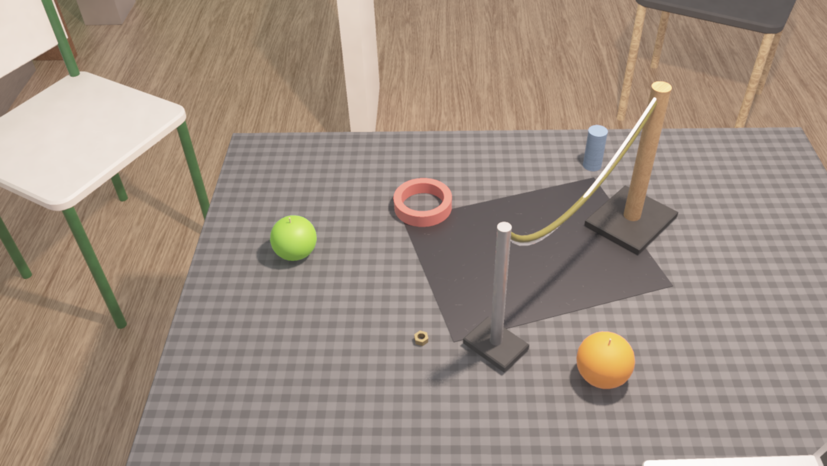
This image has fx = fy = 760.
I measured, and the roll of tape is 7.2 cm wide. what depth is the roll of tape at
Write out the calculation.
Physical size = 7.2 cm, as given
Endpoints: (394, 202), (451, 202)
Size in the image = 451 − 394 = 57 px
Distance from the camera = focal length × physical size ÷ size in the image = 760 × 7.2 ÷ 57 = 96.0 cm
